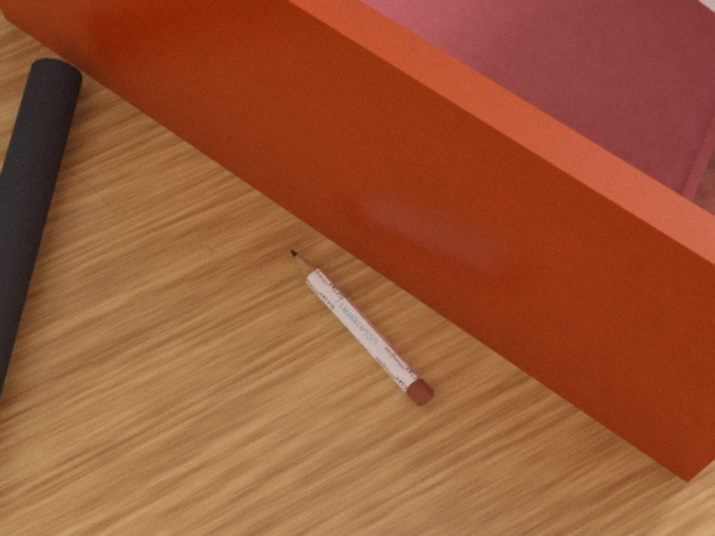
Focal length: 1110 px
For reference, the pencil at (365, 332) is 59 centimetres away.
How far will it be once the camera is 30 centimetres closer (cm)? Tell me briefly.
It works out to 29 centimetres.

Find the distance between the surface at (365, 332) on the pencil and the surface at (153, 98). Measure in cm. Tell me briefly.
It comes to 18.1 centimetres.

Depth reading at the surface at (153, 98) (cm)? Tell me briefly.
The depth is 62.8 centimetres.

